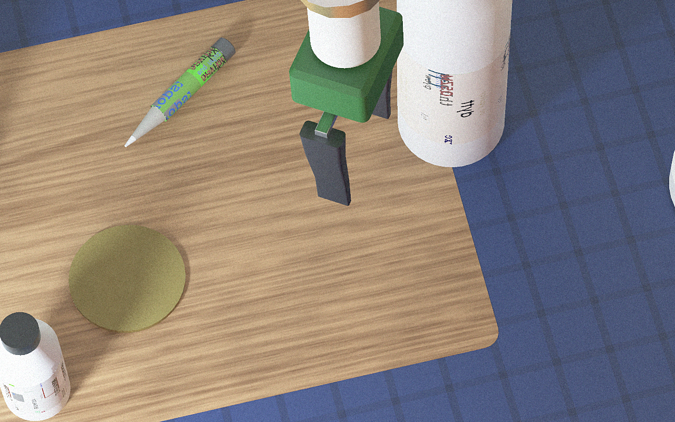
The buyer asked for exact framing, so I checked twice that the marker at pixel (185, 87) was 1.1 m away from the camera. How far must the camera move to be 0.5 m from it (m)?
0.6 m
